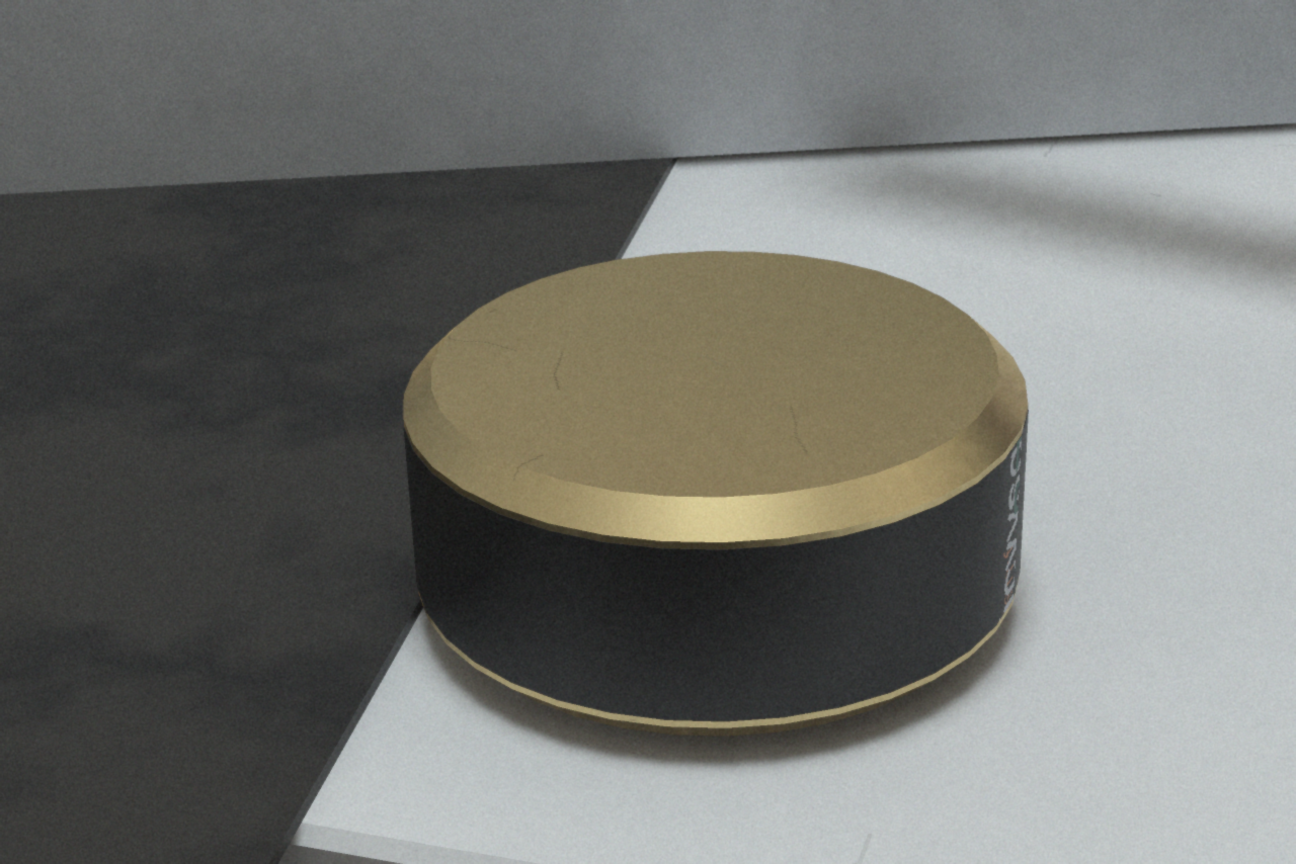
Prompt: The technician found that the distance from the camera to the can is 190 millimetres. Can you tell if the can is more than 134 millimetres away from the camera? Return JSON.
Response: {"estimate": true}

